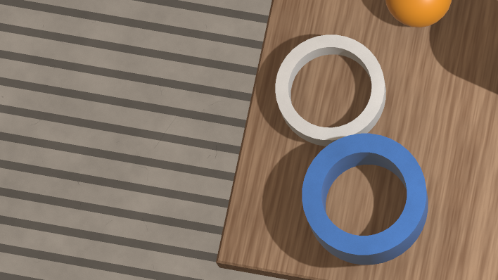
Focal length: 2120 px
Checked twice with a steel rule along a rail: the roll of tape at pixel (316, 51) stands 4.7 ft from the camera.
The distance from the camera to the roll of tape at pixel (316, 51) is 4.7 ft.
